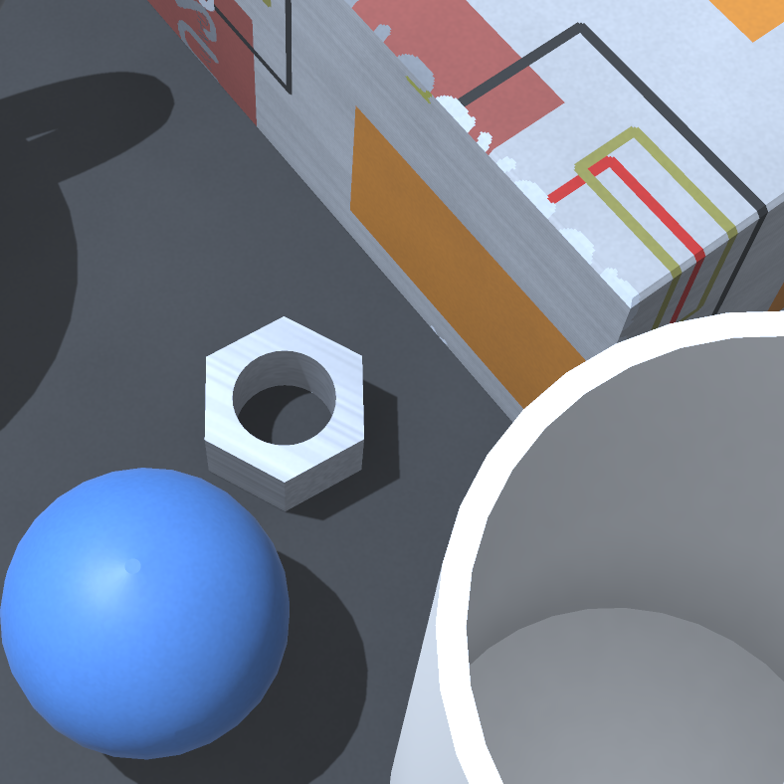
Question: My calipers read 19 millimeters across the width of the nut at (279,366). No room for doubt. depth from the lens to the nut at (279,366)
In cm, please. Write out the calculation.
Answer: Actual size: about 1.9 cm, as given
Edge pixels: (205, 413), (362, 413)
Apparent size = 362 - 205 = 157 px
Focal length: about 1660 px
Depth = focal length * actual size / apparent size = 1660 * 1.9 / 157 = 20.1 cm
